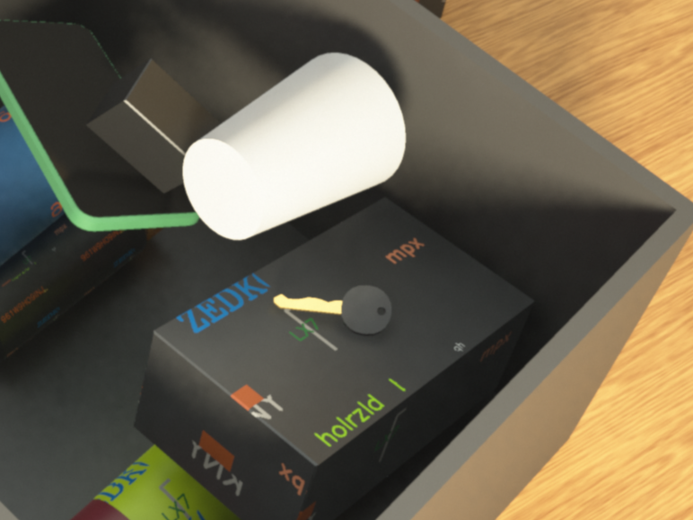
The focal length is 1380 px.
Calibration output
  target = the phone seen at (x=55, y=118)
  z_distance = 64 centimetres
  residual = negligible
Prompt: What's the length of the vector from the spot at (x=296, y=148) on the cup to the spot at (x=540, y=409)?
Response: 15.1 centimetres

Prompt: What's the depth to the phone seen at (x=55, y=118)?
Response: 64 centimetres

